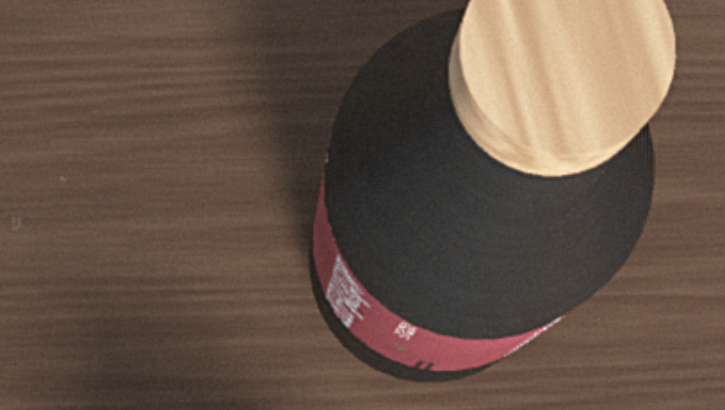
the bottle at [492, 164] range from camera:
12.2 inches
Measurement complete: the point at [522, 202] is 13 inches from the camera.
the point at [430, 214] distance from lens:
13.9 inches
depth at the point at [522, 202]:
13 inches
